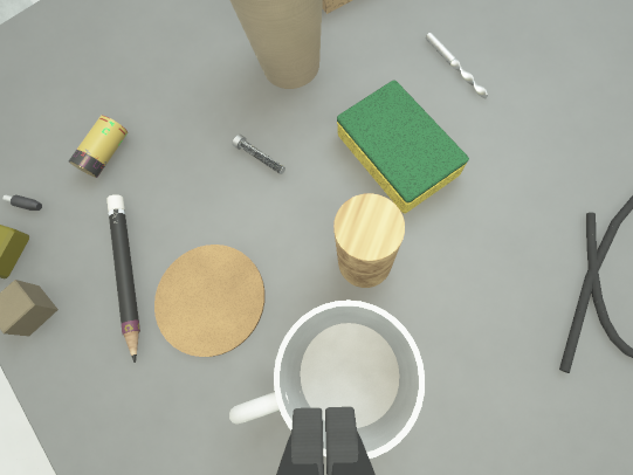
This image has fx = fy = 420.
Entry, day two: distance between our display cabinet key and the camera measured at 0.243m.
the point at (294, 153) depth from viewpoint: 0.374m.
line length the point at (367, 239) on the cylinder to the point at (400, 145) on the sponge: 0.117m.
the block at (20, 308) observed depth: 0.322m.
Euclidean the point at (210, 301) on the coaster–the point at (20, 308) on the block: 0.139m.
